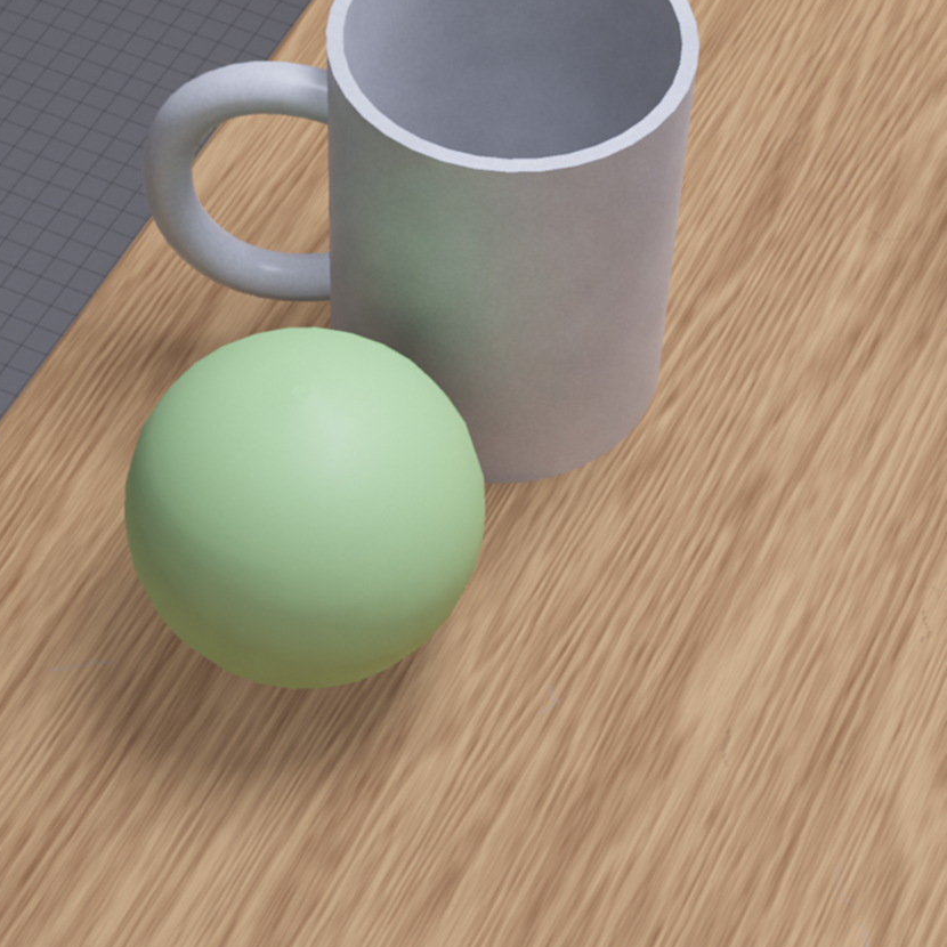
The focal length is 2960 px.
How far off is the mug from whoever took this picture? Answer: 541 millimetres
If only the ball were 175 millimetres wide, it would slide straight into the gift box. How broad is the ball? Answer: 66 millimetres
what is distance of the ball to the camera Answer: 518 millimetres
